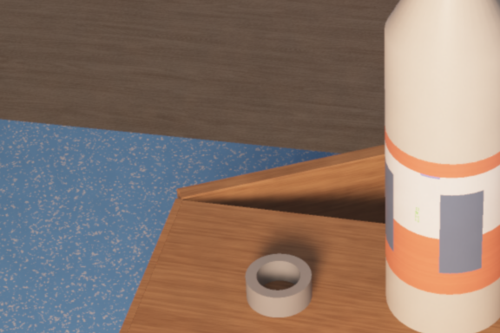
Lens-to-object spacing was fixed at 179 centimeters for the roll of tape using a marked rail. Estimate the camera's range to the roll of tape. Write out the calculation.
Distance ≈ 179.0 cm, as given
So the depth is 179.0 cm.
